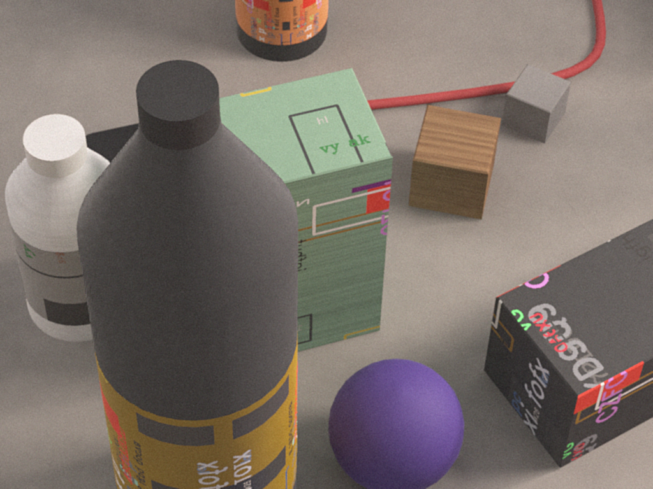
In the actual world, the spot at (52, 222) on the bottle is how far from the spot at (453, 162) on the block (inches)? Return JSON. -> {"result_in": 9.2}
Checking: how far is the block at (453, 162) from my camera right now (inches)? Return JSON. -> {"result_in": 37.4}
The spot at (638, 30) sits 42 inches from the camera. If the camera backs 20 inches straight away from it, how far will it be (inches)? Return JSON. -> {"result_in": 62}
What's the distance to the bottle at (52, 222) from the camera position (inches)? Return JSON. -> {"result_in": 33.1}
